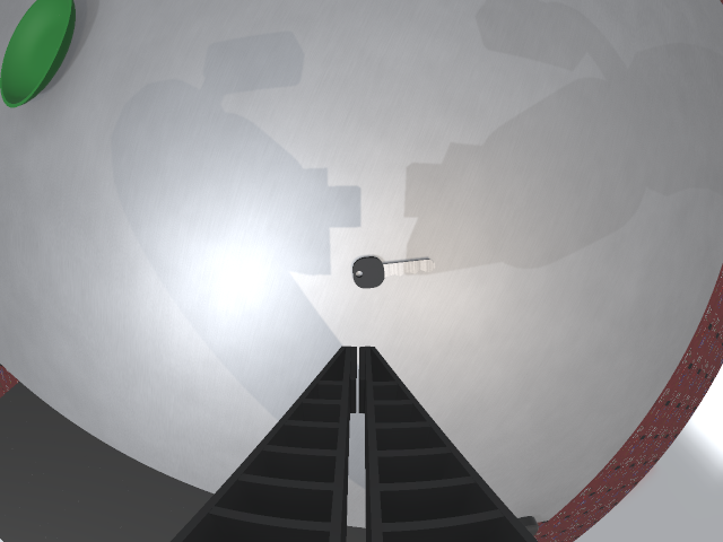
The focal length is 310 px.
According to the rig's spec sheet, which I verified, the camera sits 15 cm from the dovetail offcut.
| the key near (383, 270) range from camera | 18 cm |
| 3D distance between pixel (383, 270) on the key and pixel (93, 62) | 25 cm |
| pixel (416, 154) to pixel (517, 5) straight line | 13 cm |
